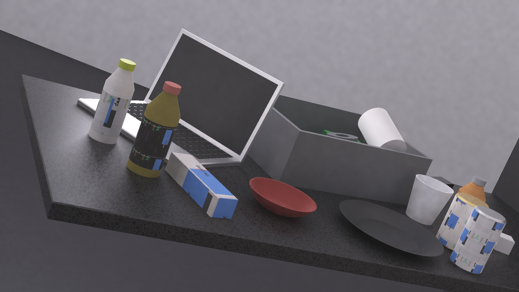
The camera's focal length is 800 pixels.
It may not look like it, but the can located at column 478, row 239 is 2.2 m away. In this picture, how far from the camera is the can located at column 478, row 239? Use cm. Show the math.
Depth ≈ 220.0 cm (given)
So the depth is 220.0 cm.
